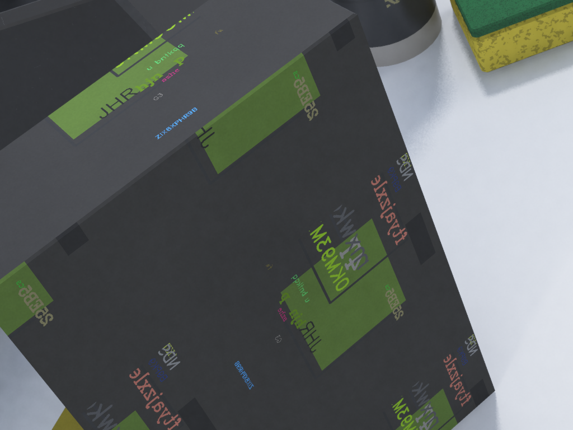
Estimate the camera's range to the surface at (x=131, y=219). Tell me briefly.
350 mm from the camera.

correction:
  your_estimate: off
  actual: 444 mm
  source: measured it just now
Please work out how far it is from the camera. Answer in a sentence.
That's given as 444 mm.

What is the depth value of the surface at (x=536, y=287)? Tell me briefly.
Depth: 679 mm.

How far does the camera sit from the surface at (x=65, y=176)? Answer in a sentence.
It's 453 mm away.

